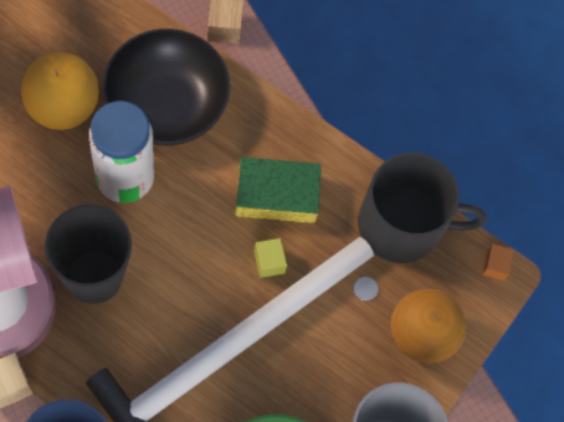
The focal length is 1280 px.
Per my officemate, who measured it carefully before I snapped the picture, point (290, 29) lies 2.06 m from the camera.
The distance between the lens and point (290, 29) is 2.06 m.
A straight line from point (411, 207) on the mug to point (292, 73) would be 0.18 m long.
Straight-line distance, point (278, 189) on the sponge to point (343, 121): 0.85 m.
